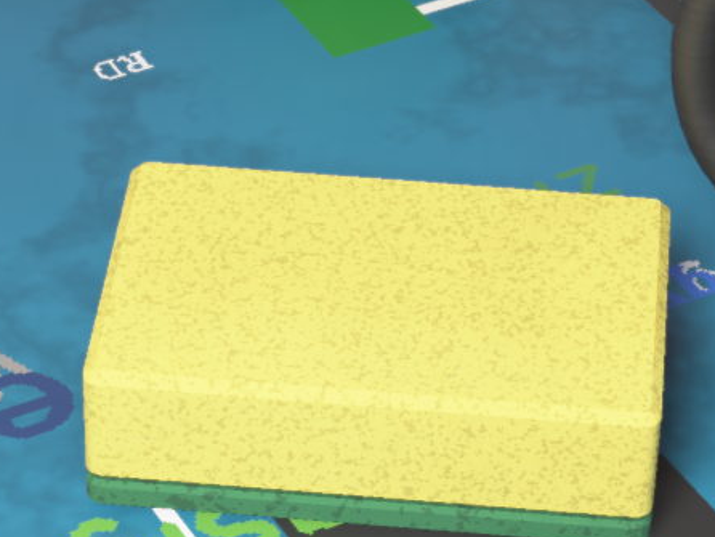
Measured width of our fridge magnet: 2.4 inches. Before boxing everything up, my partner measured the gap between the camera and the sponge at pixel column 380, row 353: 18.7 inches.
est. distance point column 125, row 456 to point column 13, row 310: 1.9 inches
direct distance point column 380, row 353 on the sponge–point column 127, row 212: 1.8 inches
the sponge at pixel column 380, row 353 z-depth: 18.7 inches
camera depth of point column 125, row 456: 18.8 inches
